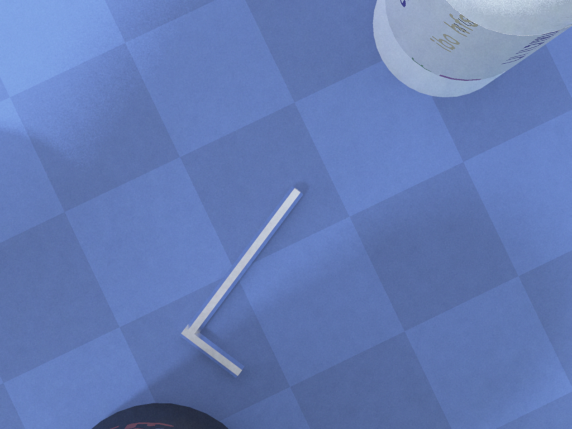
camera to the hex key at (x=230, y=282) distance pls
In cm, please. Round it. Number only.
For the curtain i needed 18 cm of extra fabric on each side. 36
